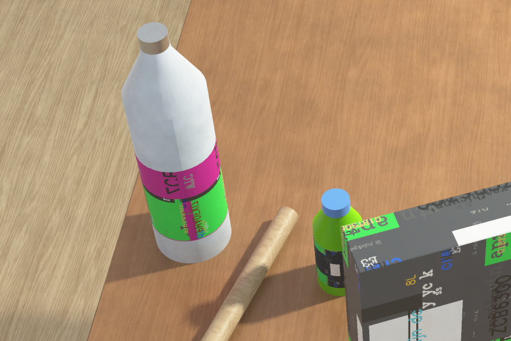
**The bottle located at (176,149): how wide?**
Around 3.4in.

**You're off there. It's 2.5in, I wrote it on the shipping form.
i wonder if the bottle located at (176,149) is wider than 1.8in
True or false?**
True.

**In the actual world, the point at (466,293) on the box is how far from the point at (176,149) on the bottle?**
Around 10.4in.

